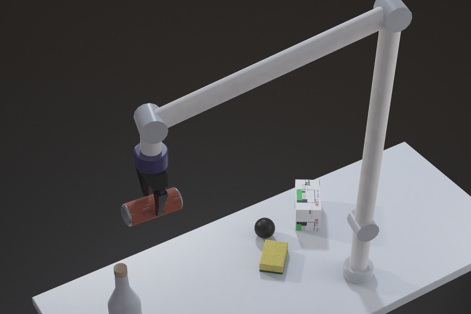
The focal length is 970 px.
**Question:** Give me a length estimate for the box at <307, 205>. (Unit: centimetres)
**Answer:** 15

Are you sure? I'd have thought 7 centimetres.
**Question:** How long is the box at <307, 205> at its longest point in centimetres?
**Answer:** 15

